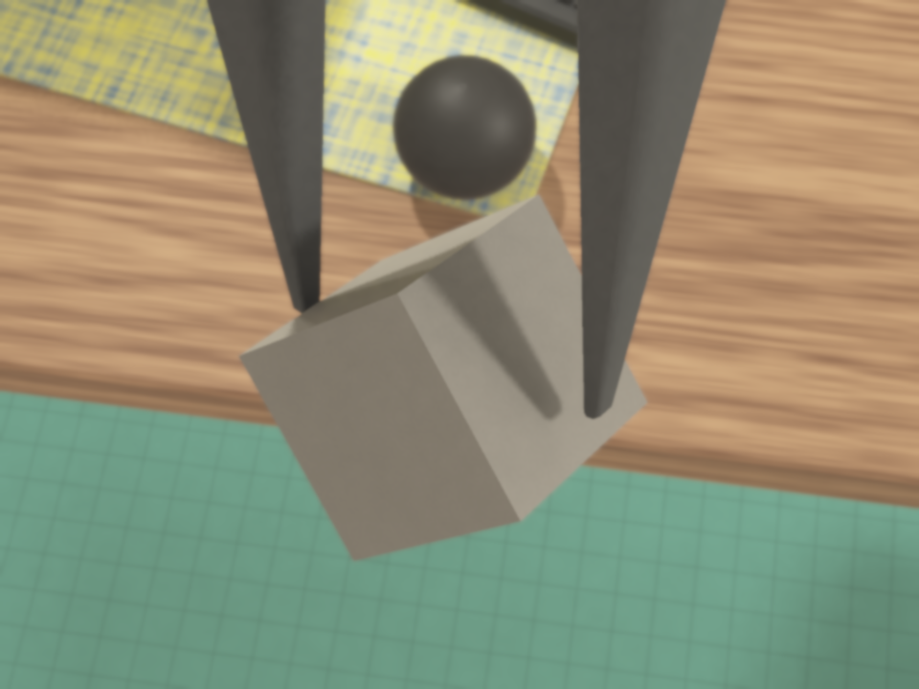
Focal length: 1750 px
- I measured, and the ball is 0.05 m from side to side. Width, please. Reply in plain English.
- 0.05 m wide.
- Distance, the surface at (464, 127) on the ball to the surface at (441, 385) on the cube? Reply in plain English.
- Straight line: 0.3 m.
